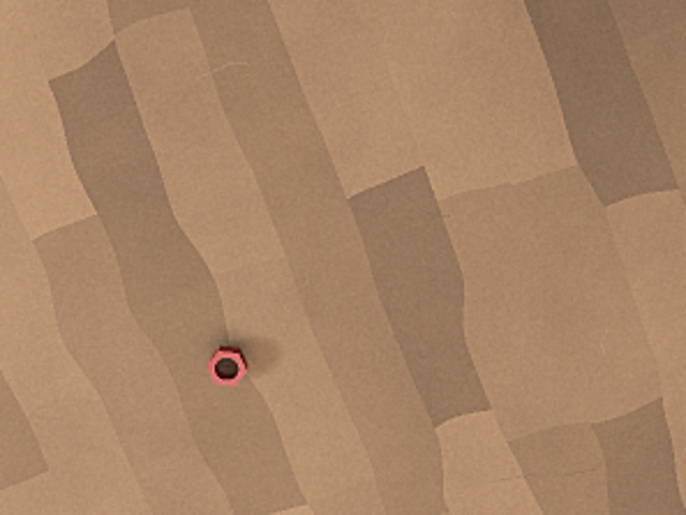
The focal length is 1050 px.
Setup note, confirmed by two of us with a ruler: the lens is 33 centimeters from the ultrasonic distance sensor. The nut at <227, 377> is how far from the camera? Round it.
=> Approximately 29 centimeters
